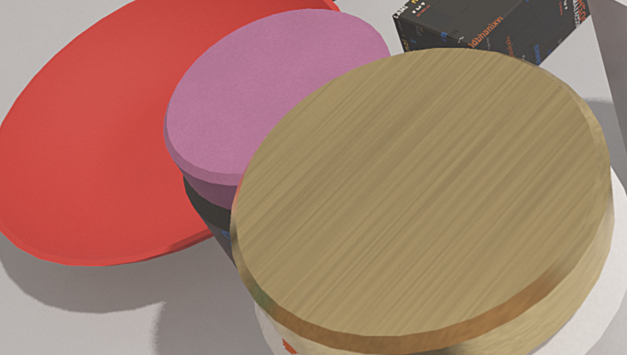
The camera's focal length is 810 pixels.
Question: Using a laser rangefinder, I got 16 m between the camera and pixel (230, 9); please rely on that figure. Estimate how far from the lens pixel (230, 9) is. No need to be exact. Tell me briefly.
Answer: I think there's been a mix-up: it looks like 16 inches, not 16 m.

